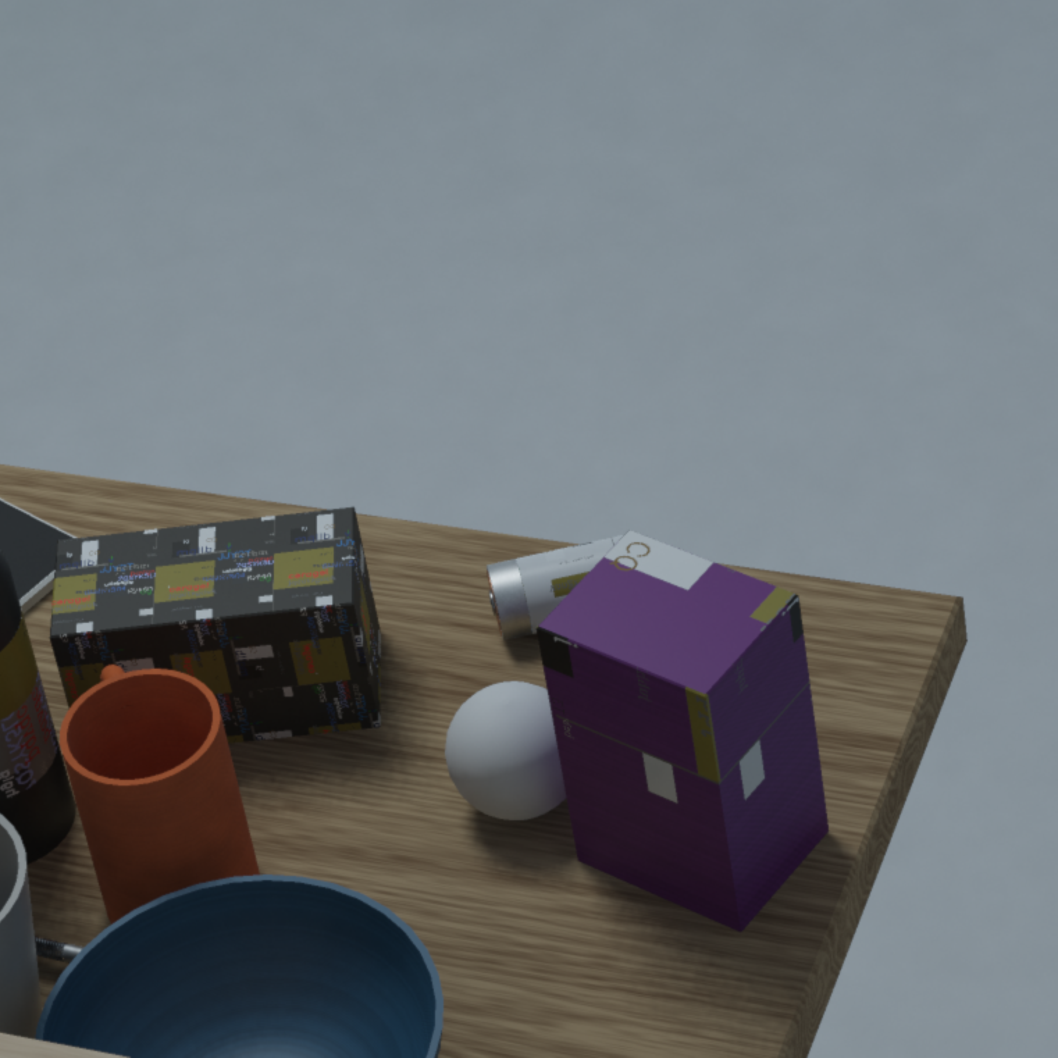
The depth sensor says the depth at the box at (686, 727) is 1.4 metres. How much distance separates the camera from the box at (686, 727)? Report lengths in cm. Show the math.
Distance from the camera = 140.0 cm (given)
There's nothing to calculate: the depth is 140.0 cm.
